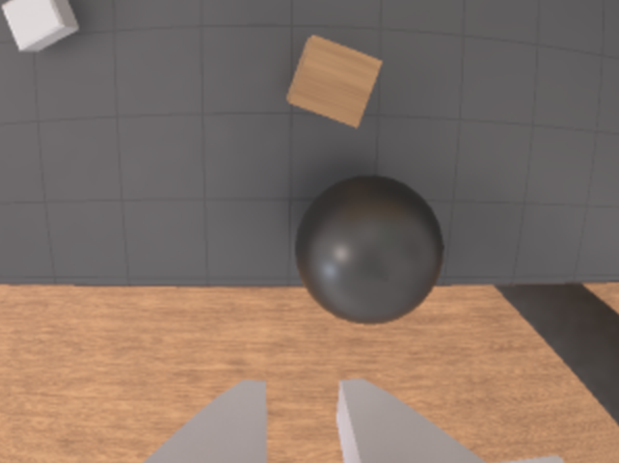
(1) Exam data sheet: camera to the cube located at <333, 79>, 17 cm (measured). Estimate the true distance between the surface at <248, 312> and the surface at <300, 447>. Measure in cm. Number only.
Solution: 32.4
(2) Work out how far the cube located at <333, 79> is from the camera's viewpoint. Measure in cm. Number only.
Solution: 17
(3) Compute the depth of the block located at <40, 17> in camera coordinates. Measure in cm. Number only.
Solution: 15.8
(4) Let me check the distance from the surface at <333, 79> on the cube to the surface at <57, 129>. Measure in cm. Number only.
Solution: 10.5
